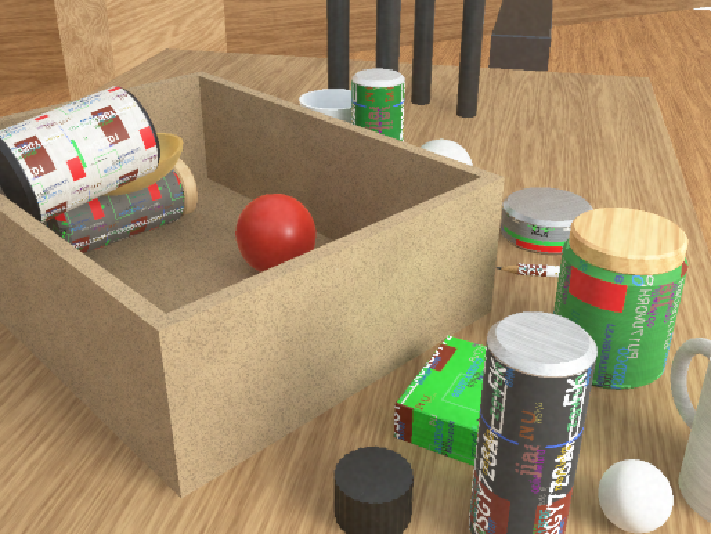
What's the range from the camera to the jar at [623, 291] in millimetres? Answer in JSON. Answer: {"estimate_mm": 527}
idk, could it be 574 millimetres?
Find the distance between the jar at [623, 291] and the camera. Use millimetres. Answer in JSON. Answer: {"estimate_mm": 527}
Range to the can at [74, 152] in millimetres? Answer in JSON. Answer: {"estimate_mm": 582}
